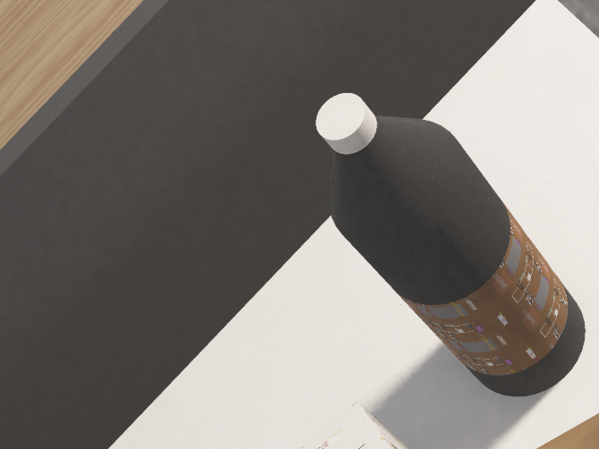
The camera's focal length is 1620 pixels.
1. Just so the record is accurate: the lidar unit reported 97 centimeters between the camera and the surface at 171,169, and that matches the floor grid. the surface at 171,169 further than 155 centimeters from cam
no
